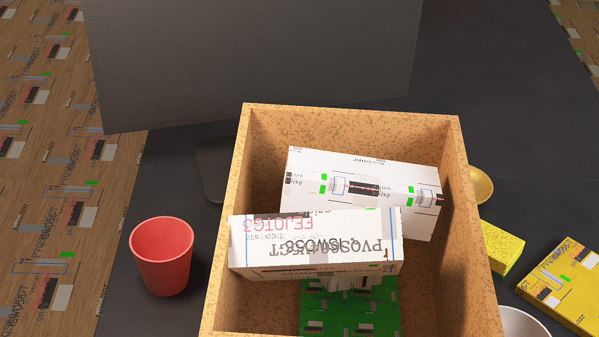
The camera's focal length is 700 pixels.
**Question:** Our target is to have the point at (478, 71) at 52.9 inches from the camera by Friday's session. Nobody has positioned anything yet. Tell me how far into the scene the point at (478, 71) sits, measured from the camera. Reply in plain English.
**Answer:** The scene depth at the point at (478, 71) is 58.4 inches.

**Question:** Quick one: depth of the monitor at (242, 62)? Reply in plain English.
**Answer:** The camera sees the monitor at (242, 62) at a depth of 42.1 inches.

